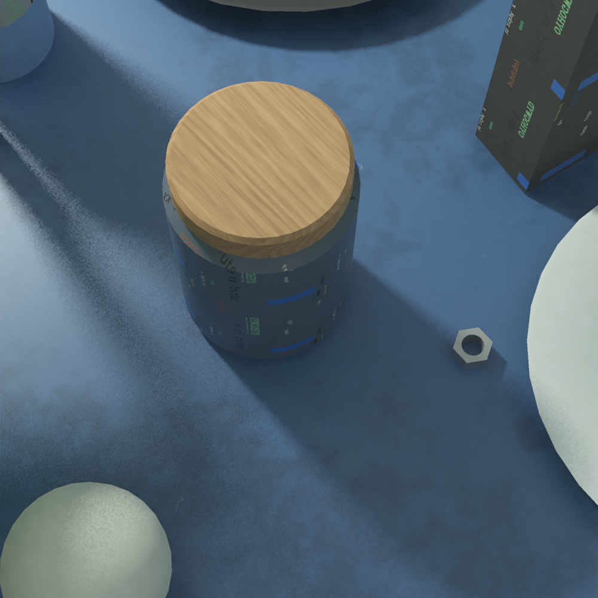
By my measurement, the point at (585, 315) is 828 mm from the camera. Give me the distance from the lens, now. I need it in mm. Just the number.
828
